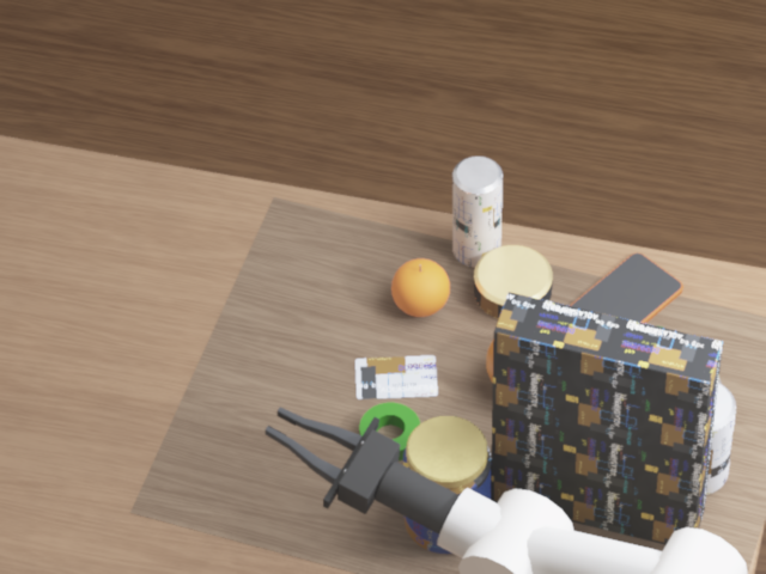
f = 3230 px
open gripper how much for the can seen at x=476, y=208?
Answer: Roughly 0.05 m.
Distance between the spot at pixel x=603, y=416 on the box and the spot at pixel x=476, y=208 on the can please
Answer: Roughly 0.37 m.
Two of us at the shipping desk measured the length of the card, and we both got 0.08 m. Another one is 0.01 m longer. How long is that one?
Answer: 0.09 m.
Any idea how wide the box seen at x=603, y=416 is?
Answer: Roughly 0.21 m.
